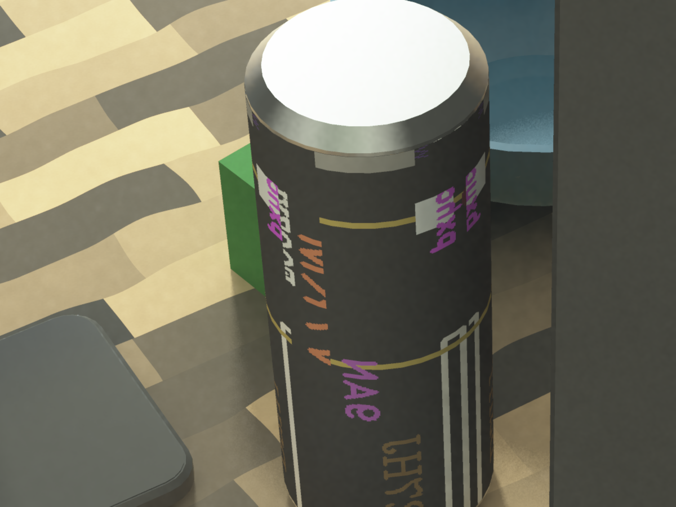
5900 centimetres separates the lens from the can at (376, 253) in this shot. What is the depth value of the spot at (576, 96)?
It's 39.2 centimetres away.

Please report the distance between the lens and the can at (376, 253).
I think there's been a mix-up: it looks like 52.1 centimetres, not 5900 centimetres.

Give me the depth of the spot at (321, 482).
Depth: 57.9 centimetres.

